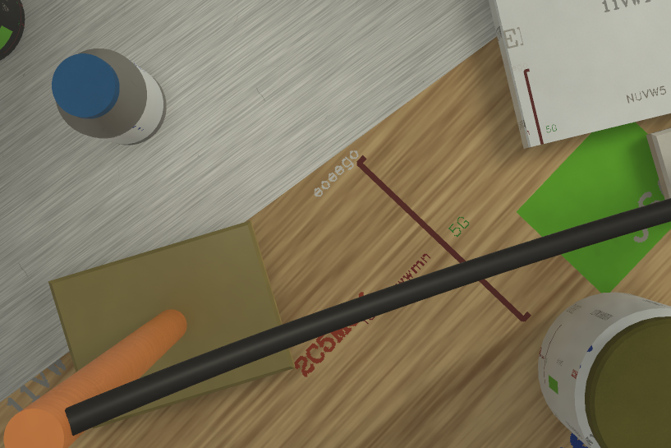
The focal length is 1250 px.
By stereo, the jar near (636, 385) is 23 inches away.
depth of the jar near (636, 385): 23 inches
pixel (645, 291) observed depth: 28 inches
